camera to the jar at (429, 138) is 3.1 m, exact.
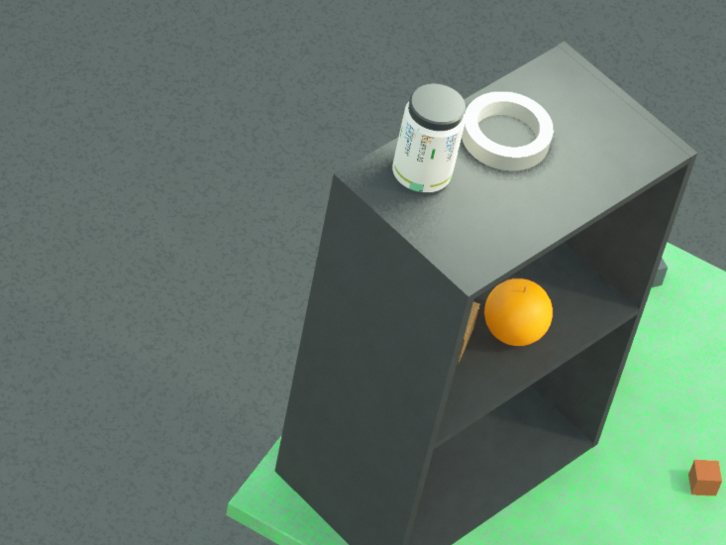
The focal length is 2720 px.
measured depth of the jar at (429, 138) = 3.1 m.
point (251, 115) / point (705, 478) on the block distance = 1.9 m.
